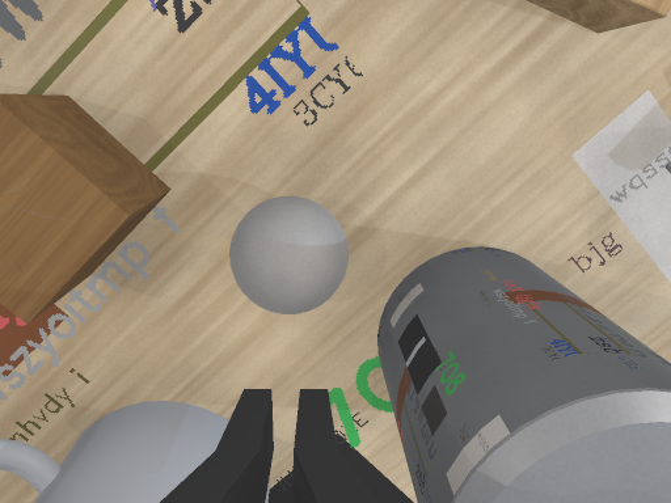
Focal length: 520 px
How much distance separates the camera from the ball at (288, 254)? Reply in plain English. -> The depth is 15.7 centimeters.
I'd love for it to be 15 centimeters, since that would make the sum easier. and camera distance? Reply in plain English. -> Its depth is about 15.7 centimeters.
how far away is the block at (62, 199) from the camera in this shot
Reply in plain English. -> About 14.3 centimeters from the camera.
